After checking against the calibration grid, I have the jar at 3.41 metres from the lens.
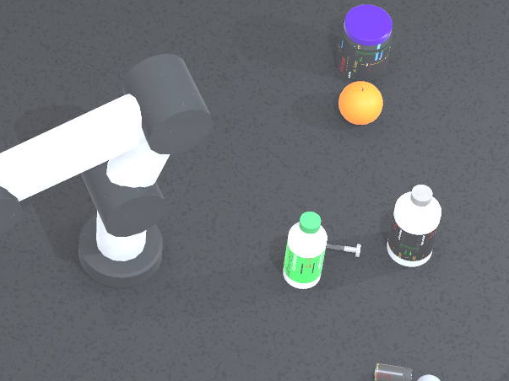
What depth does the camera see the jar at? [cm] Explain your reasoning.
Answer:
Depth ≈ 341.0 cm (your figure)
There's nothing to calculate: the depth is 341.0 cm.
